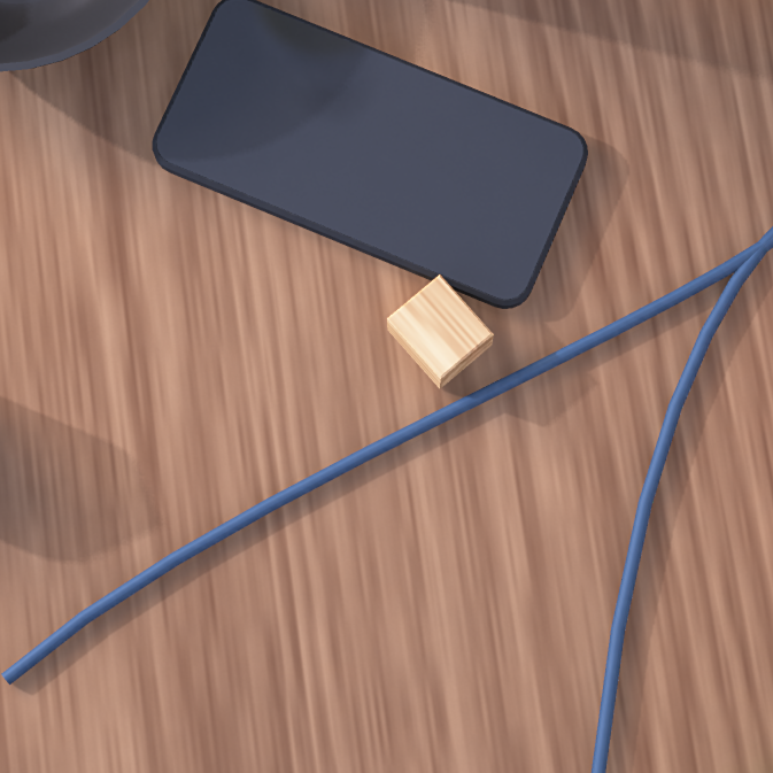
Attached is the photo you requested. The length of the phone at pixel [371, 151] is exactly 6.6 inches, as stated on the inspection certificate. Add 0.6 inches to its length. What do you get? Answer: That comes to 7.2 inches.
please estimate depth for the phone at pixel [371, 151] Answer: It's 35.3 inches away.
